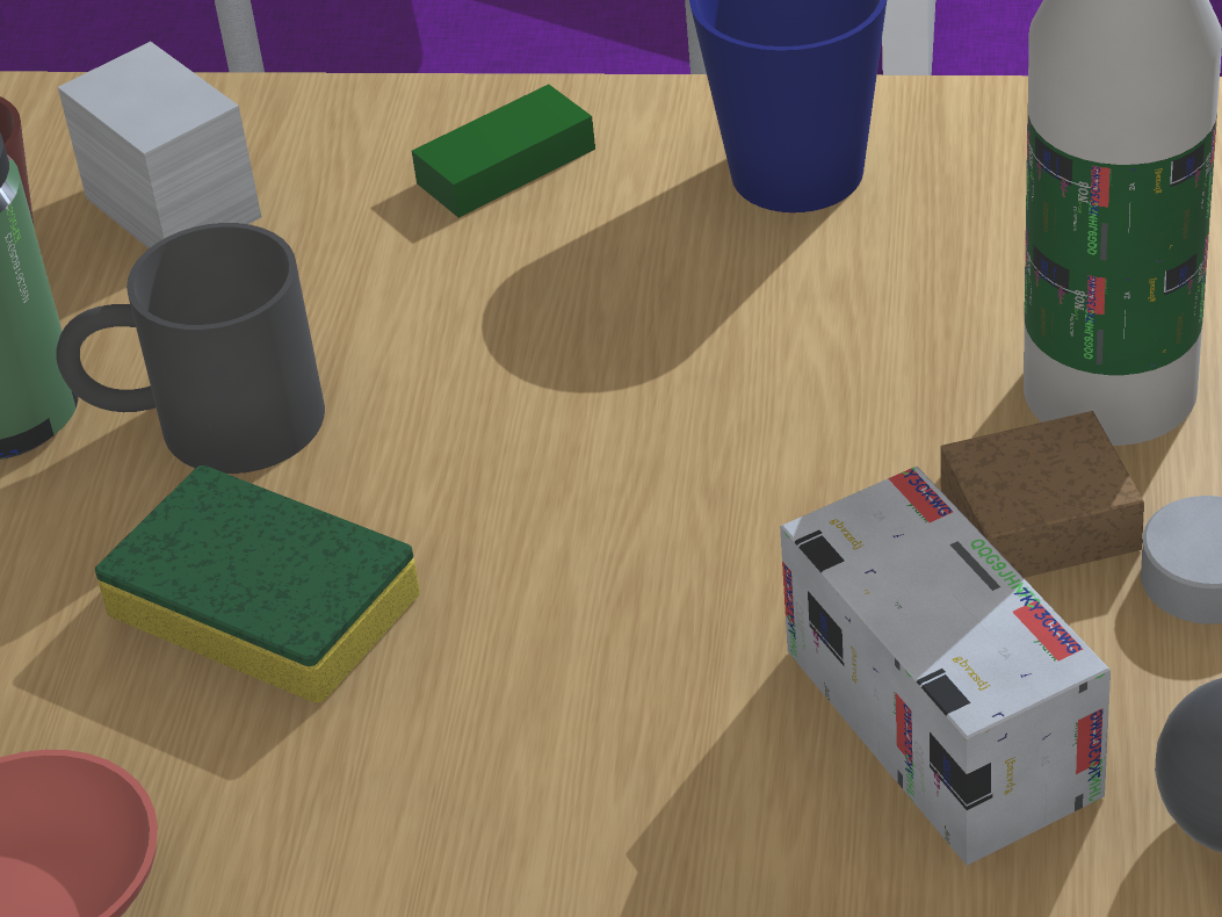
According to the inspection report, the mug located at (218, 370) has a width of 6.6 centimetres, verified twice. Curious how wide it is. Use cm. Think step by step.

Actual span ≈ 6.6 cm (from the question)
No estimate is needed, so the answer is 6.6 cm.
